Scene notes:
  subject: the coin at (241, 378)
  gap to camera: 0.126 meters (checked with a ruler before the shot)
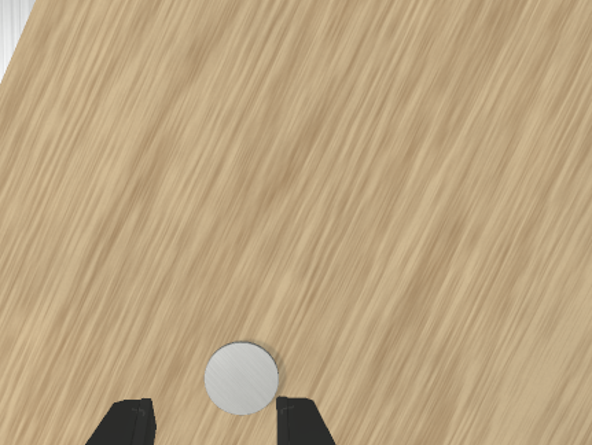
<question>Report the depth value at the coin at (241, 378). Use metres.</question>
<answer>0.126 meters</answer>
